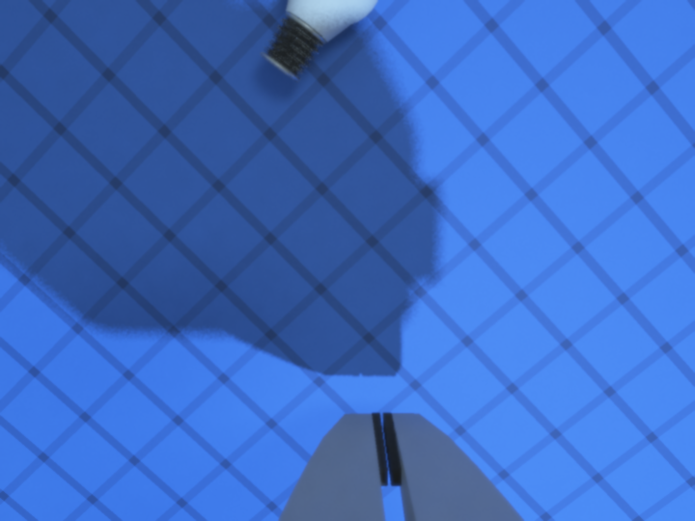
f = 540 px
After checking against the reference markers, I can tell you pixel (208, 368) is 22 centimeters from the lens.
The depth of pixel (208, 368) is 22 centimeters.
